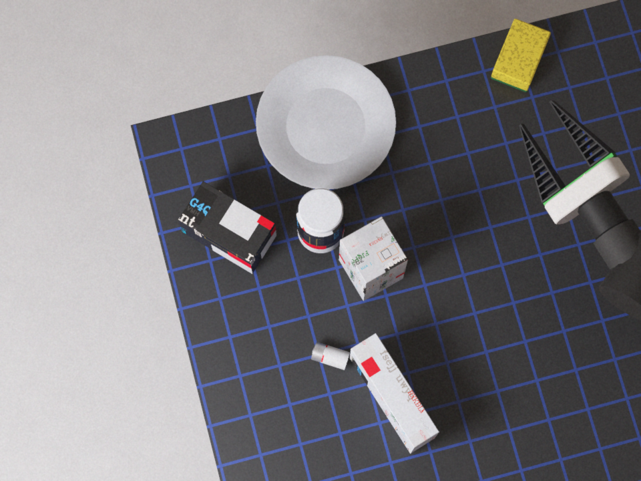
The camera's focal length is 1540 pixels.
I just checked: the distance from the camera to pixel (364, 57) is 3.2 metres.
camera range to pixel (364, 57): 3.2 metres
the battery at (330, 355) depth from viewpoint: 2.29 metres
